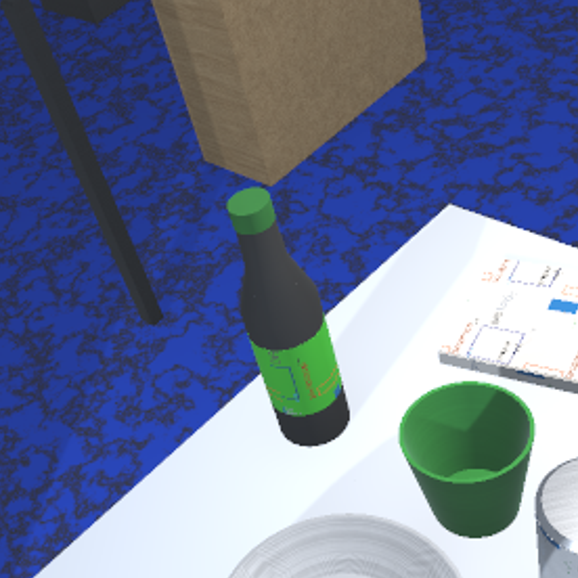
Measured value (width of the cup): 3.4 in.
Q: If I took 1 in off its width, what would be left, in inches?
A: 2.4 in
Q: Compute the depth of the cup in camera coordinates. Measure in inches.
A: 28.5 in
